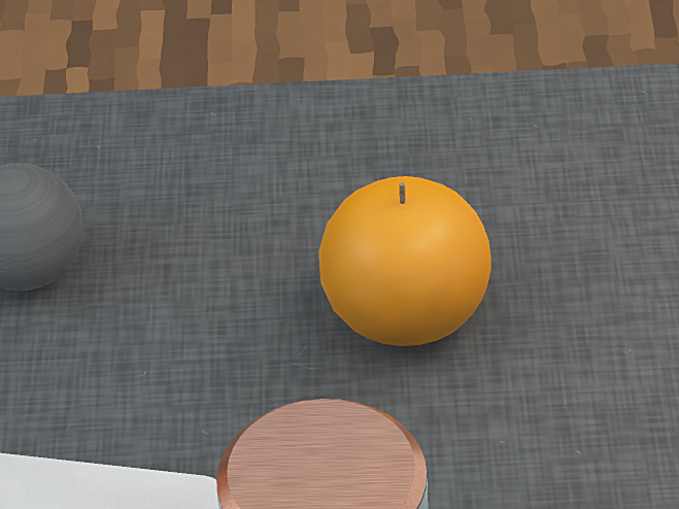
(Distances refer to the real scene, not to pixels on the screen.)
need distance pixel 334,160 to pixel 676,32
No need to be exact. approx 157cm
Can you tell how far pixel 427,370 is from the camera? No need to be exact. The depth is 101cm.
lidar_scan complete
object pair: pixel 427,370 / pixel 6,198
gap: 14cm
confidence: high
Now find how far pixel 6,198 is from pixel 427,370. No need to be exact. I'll go with the given 14cm.
